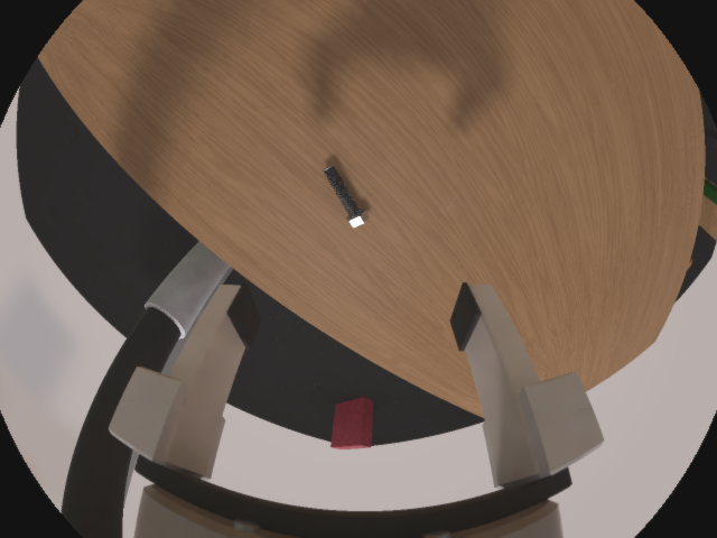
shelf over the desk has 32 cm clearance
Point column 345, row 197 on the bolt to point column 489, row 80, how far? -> 14.3 cm
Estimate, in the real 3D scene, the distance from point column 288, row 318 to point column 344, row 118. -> 162.5 cm
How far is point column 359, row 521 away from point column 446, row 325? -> 26.9 cm
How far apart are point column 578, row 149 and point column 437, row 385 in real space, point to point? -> 40.6 cm
